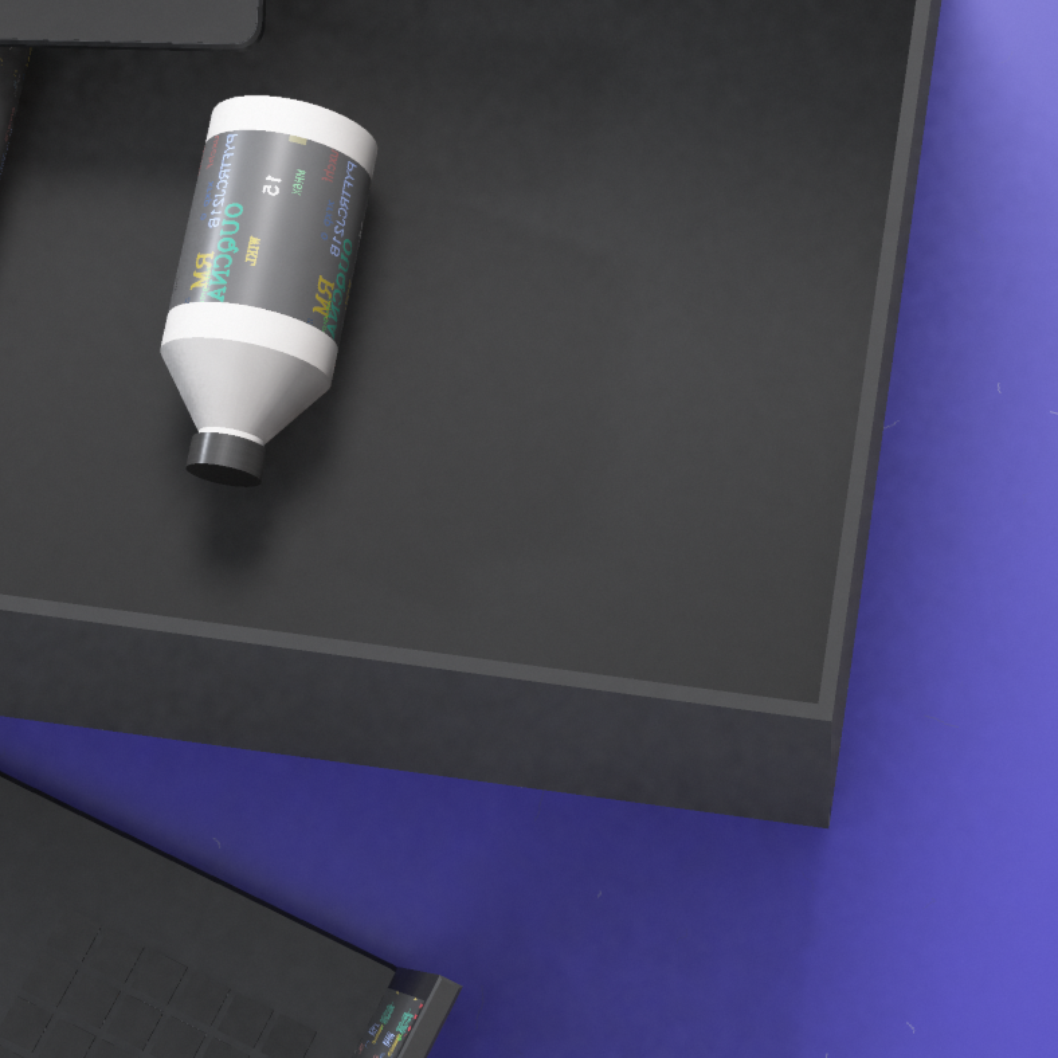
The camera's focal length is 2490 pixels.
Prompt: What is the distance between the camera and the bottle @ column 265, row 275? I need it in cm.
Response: 98 cm

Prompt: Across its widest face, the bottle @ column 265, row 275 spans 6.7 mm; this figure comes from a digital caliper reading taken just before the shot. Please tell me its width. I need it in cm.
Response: About 6.7 cm, going by the photo. Is 6.7 mm a typo?

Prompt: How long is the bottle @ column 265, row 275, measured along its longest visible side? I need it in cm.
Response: 15.7 cm

